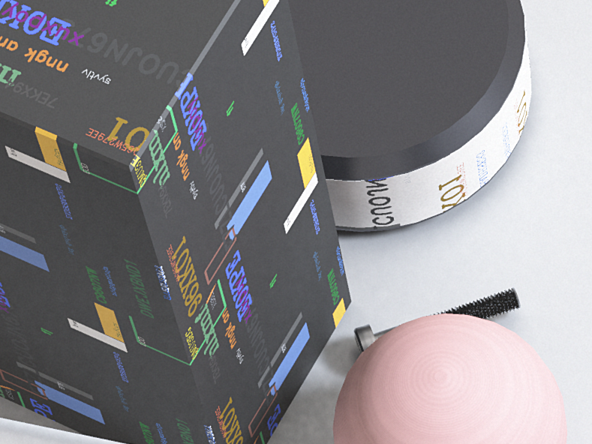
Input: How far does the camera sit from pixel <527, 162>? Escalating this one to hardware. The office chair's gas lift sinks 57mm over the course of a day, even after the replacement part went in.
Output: Somewhere near 901mm.
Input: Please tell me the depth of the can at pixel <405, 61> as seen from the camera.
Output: 879mm from the camera.
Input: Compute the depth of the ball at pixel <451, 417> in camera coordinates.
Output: Roughly 805mm.
